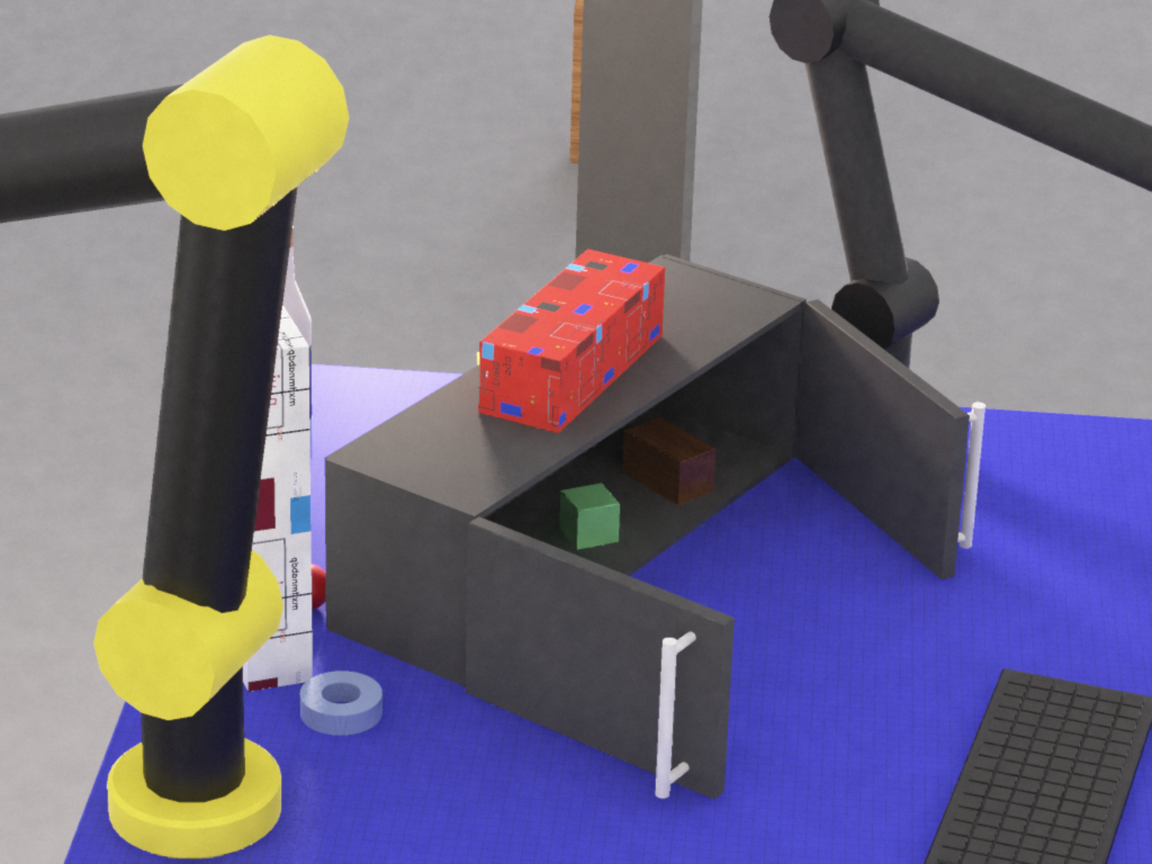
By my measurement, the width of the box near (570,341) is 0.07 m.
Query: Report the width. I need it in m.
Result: 0.07 m
